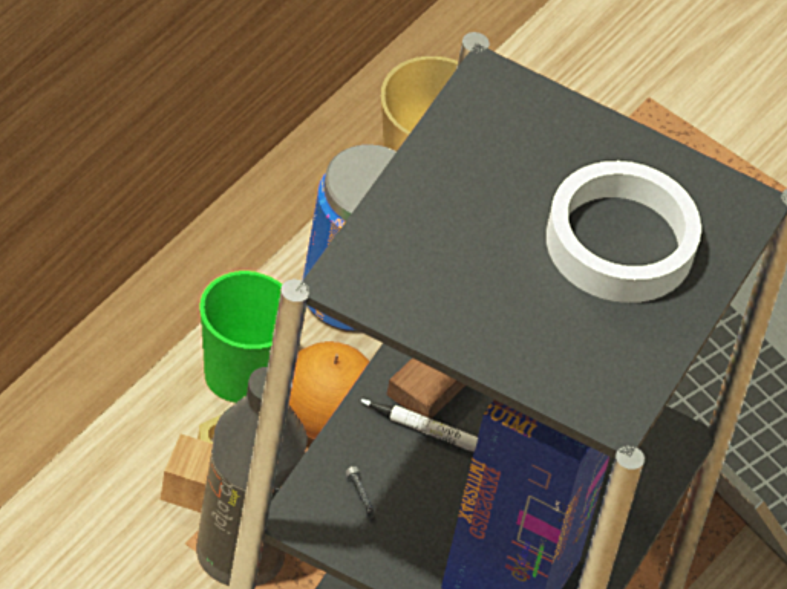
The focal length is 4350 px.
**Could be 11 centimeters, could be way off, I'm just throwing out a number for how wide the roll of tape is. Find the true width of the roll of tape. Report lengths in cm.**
9

